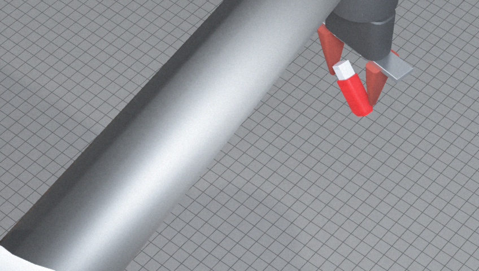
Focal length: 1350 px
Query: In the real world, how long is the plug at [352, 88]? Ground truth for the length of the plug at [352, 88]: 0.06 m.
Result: It's 0.06 m long.
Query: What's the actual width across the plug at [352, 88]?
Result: 0.02 m
